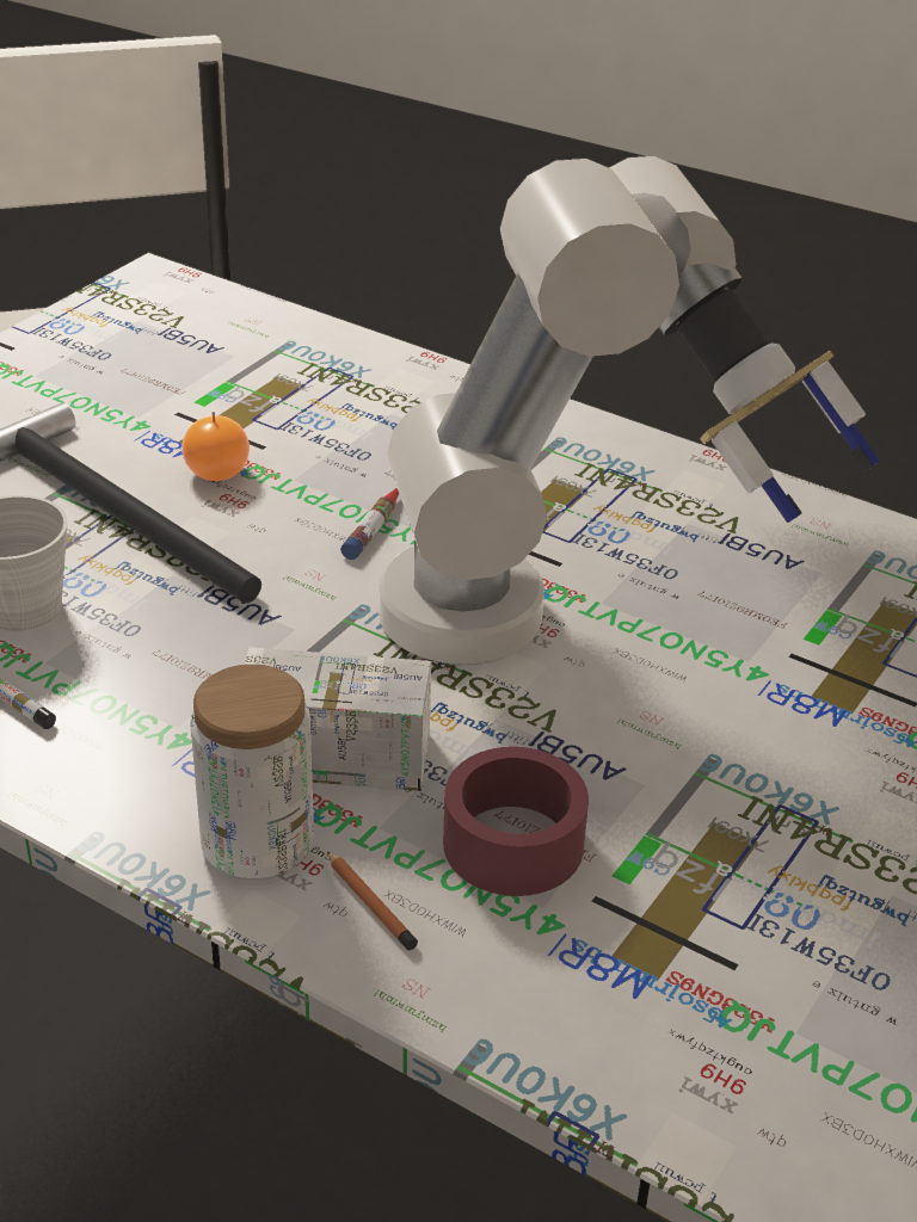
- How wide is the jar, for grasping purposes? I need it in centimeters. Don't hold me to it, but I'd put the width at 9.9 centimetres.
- 7.7 centimetres
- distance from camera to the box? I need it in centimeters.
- 122.7 centimetres
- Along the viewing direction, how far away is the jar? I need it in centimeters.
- 112.6 centimetres
